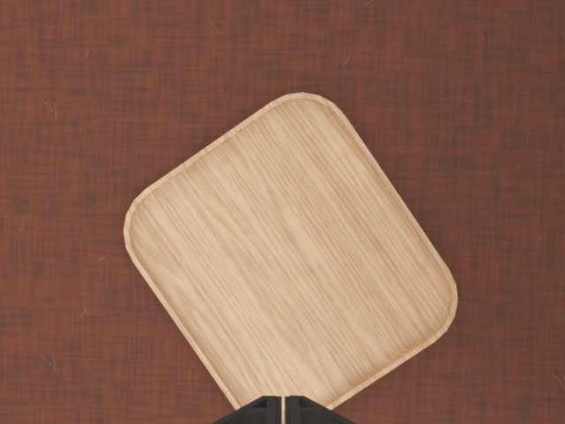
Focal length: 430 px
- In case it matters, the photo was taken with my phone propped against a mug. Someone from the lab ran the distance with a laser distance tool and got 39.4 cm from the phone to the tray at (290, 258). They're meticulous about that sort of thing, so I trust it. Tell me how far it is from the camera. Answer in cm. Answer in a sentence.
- The tray at (290, 258) is at a depth of 39.4 cm.
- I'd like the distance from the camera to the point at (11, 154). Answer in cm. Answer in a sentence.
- The depth of the point at (11, 154) is 39.8 cm.
